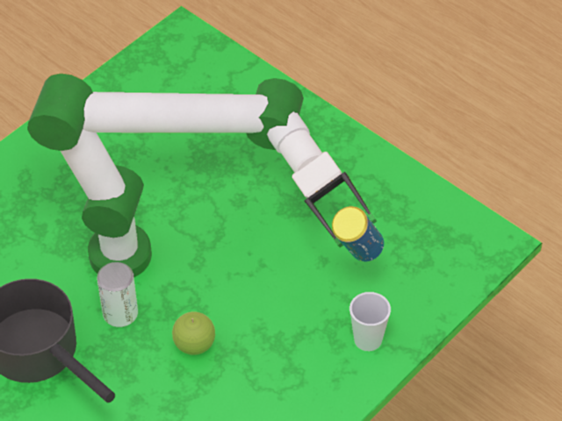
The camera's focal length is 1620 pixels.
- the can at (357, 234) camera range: 2.9 m.
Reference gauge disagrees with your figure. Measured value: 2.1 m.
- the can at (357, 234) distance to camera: 2.1 m.
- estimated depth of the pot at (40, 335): 2.2 m.
